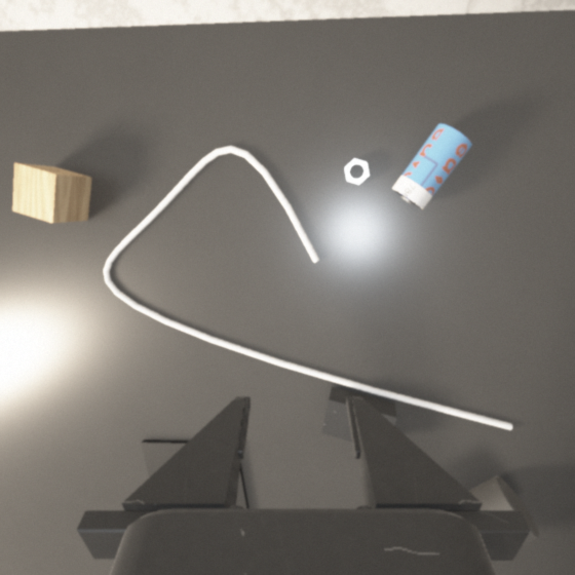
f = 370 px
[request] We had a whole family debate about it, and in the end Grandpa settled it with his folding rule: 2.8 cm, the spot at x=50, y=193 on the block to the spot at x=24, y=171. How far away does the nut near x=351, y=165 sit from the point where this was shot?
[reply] It's 26.8 cm away.
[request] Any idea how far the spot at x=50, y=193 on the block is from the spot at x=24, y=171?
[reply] The answer is 2.8 cm.
